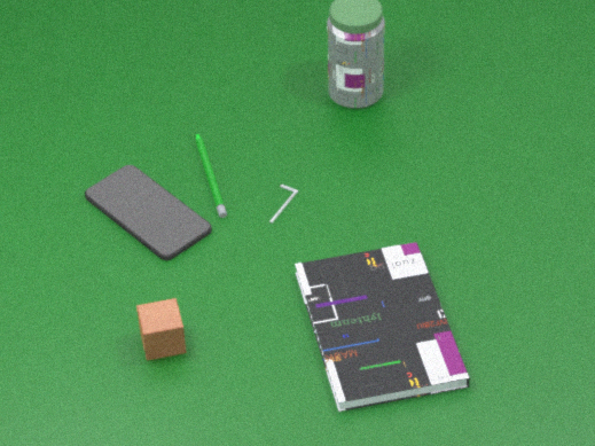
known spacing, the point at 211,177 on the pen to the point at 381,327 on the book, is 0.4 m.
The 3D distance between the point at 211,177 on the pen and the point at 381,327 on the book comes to 0.4 m.
